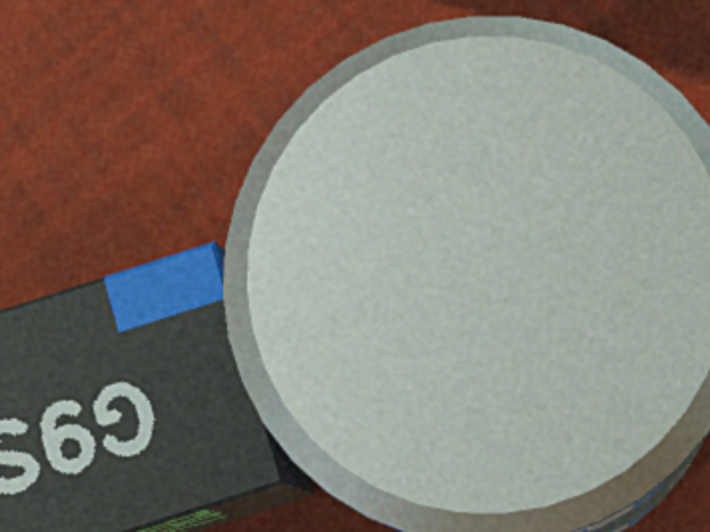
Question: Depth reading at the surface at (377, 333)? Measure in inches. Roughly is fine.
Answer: It's about 11 inches away.

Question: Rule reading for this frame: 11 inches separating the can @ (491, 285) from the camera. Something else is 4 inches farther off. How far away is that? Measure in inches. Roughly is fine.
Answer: Going by the figure you gave, it's 15 inches.

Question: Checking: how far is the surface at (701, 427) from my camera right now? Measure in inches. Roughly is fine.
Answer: 11 inches.

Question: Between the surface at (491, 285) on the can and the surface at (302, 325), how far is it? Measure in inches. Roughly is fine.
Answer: I get 1 inch.

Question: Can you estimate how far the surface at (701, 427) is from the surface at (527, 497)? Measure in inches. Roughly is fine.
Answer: 1 inch

